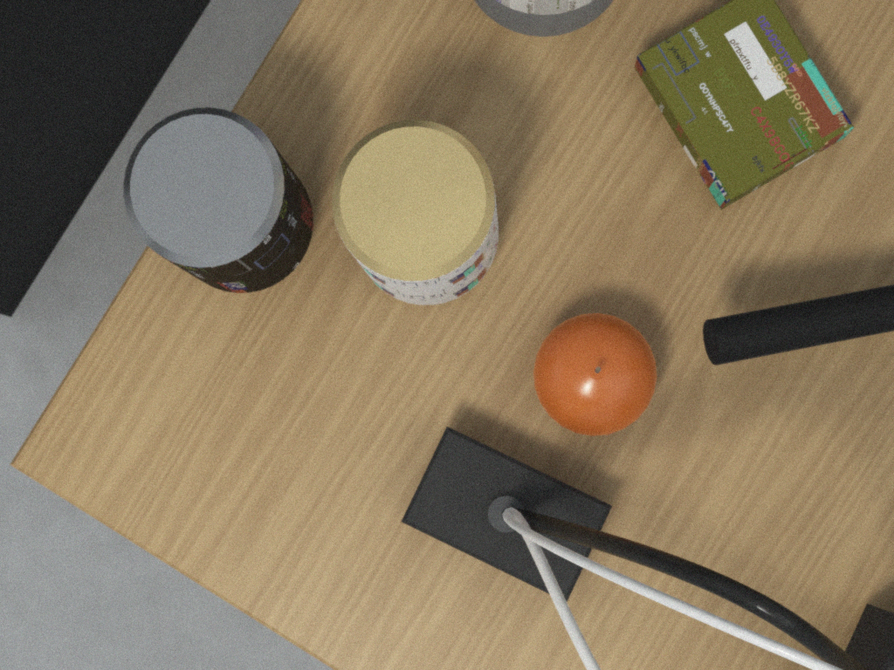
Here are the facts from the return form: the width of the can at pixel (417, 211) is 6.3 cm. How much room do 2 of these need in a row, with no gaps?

12.6 cm

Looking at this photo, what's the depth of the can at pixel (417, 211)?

about 62.2 cm

